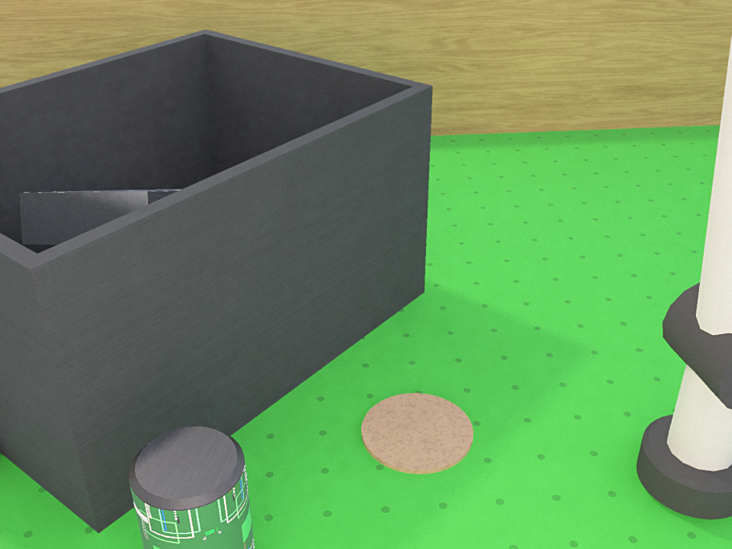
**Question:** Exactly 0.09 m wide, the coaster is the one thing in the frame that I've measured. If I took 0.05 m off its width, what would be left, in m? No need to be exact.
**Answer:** 0.04

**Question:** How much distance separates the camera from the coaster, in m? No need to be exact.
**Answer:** 0.66

